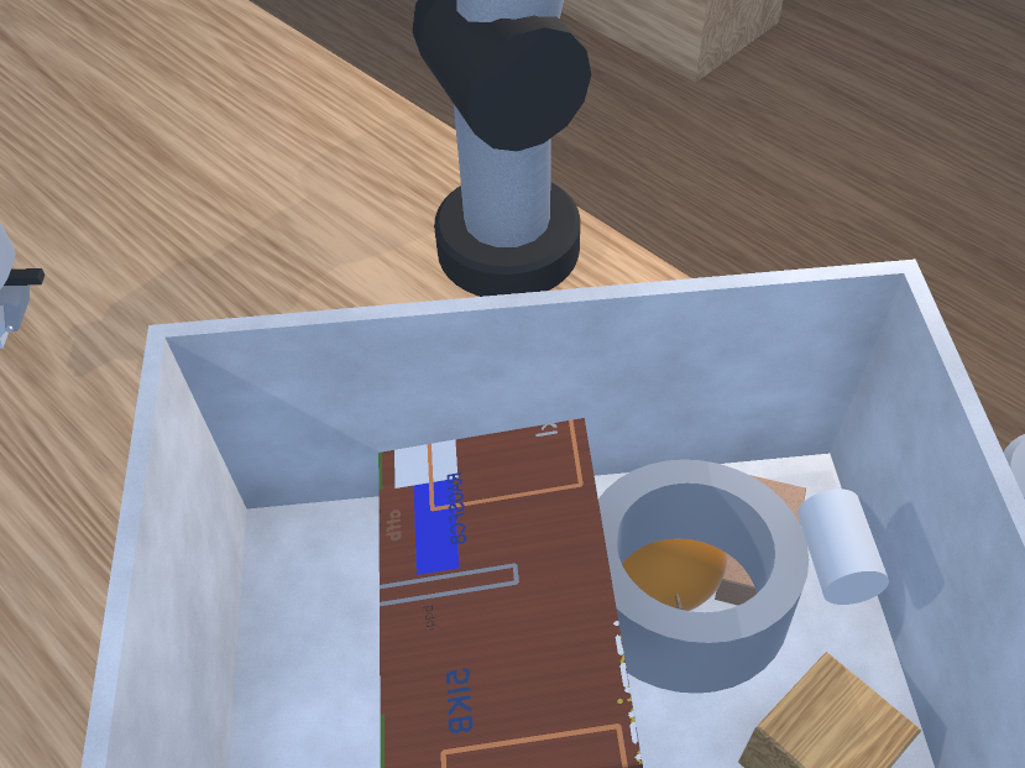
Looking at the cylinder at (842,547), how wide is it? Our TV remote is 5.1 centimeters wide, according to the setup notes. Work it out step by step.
Distance ≈ 46.4 cm
Opposite edges: (812, 556), (871, 537)
Span in pixels = √((871 − 812)² + (556 − 537)²) = 62 px
Focal length ≈ 1000 px
Real span = distance × span in pixels / focal length = 46.4 × 62 / 1000 = 2.9 cm
